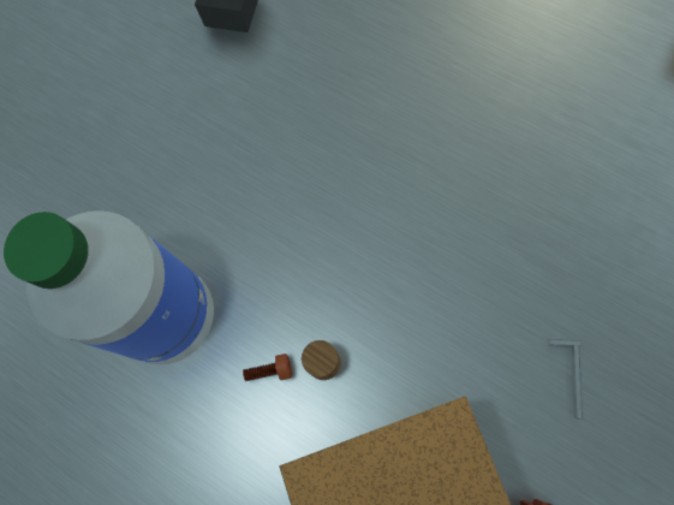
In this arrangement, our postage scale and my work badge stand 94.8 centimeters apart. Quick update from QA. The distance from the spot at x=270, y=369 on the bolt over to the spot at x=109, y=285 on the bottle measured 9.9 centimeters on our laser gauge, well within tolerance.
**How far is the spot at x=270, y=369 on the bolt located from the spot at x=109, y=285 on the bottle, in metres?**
0.099 m

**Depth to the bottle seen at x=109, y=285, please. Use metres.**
0.226 m

